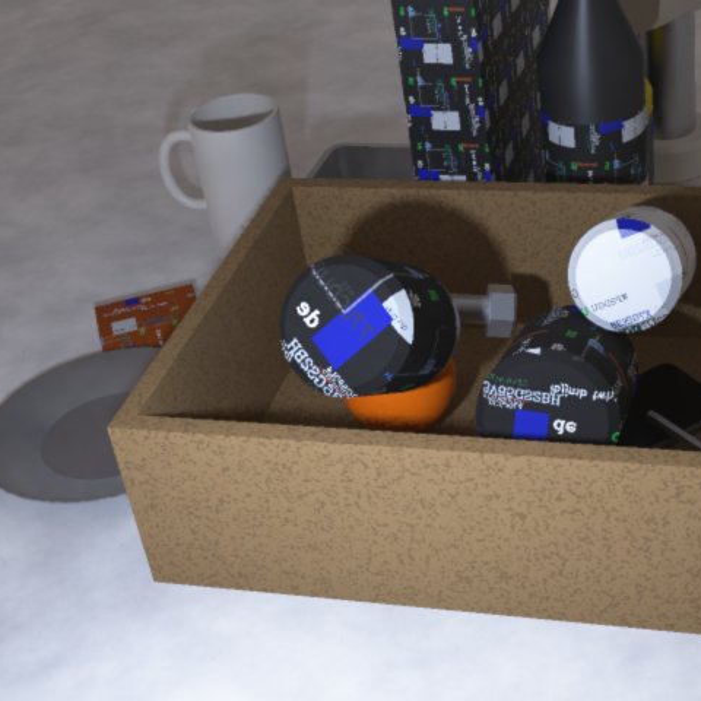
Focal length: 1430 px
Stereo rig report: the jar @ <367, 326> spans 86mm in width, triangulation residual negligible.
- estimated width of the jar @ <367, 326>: 86mm
